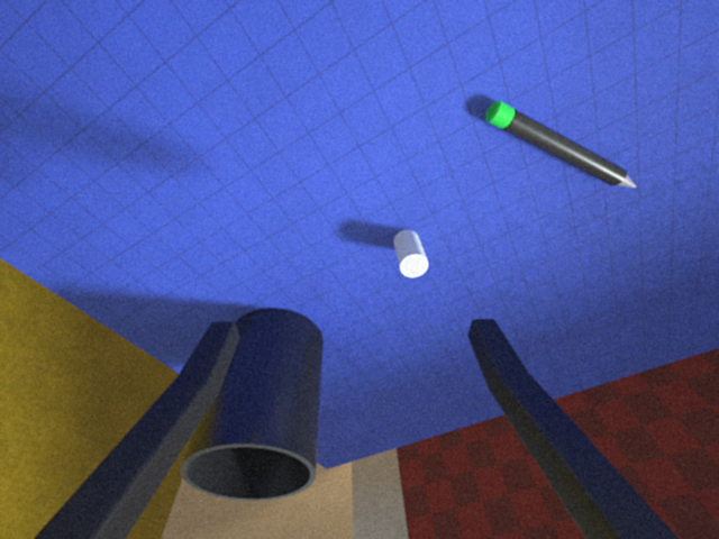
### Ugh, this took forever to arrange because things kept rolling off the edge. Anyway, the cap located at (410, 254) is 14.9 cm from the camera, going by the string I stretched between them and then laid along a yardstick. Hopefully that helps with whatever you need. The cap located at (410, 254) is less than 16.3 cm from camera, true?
yep

